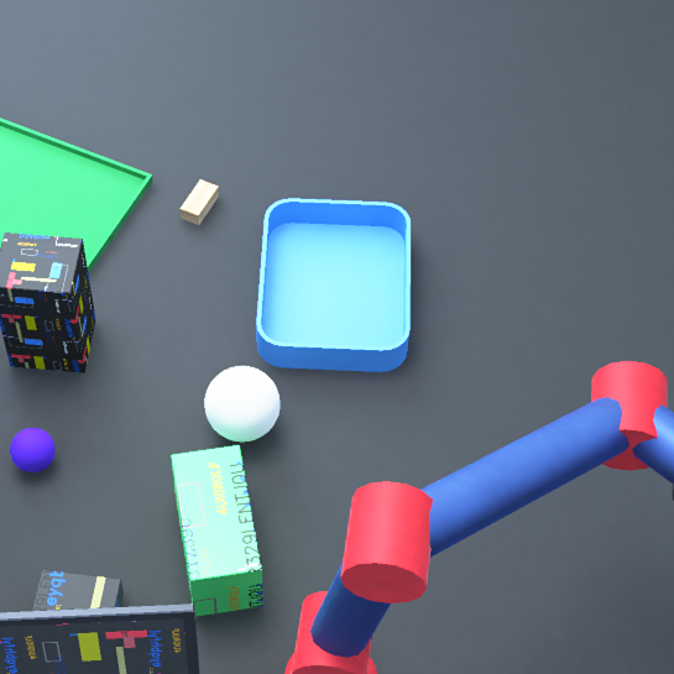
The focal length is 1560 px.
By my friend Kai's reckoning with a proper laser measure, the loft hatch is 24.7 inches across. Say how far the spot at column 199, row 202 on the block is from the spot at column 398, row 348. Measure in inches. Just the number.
11.4
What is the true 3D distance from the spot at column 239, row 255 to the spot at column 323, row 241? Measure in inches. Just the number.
3.6
